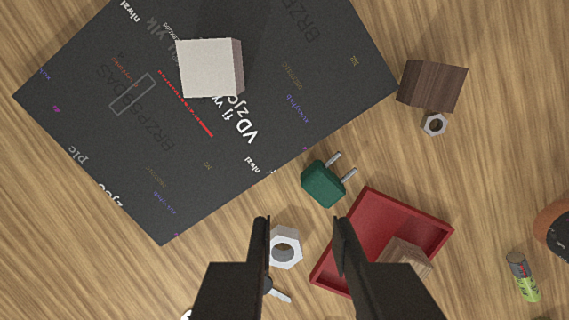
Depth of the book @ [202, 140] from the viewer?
Looks like 0.228m.
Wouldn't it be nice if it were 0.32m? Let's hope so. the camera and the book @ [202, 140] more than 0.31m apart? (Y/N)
N
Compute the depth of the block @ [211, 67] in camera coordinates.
Around 0.178m.
